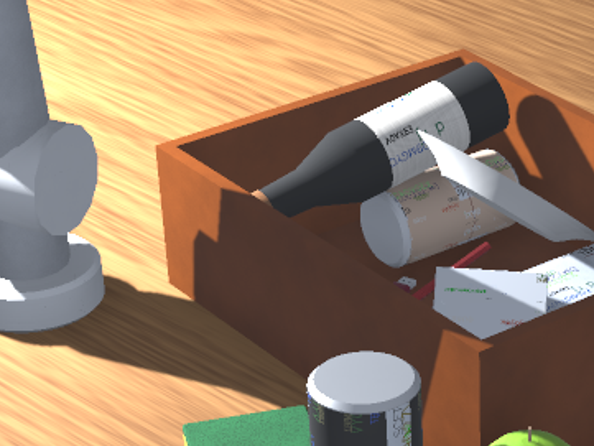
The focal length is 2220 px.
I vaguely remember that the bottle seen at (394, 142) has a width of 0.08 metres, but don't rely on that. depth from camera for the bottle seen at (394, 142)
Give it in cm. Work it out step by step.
True size ~ 5.8 cm
Edges: (363, 115), (397, 183)
Apparent size = sqrt((397 - 363)**2 + (183 - 115)**2) = 76 px
Depth = focal length * true size / apparent size = 2220 * 5.8 / 76 = 169.4 cm
